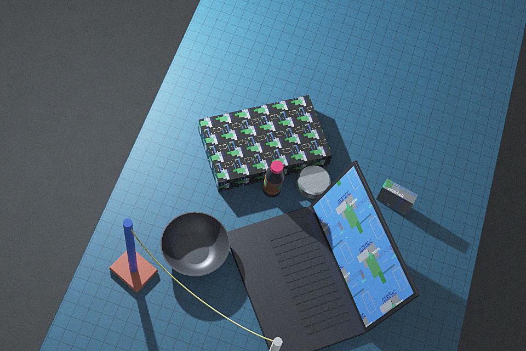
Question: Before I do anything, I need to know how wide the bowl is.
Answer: It measures about 16cm.

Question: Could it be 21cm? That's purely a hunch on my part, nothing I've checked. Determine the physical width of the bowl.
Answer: Something like 16cm.

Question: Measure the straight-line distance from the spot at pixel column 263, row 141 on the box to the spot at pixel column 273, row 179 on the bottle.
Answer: I get 13cm.

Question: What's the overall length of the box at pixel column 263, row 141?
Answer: That's around 31cm.

